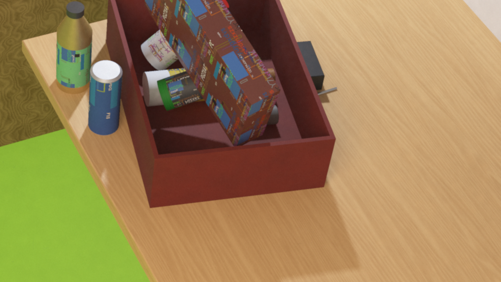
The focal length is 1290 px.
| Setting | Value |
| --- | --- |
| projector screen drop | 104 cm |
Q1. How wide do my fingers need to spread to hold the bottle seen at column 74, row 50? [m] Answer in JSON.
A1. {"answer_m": 0.06}

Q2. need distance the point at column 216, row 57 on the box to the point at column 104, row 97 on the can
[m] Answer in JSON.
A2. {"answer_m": 0.24}

